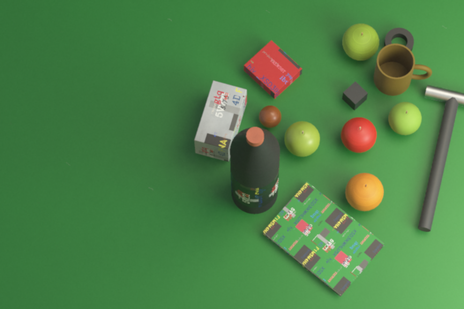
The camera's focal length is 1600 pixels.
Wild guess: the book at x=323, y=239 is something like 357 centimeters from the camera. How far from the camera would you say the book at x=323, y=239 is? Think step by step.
Physical span ≈ 18.9 cm
Endpoints: (284, 207), (362, 270)
Span in the image = sqrt((362 - 284)^2 + (270 - 207)^2) = 100 px
Depth = focal length * physical span / span in the image = 1600 * 18.9 / 100 = 302.4 cm
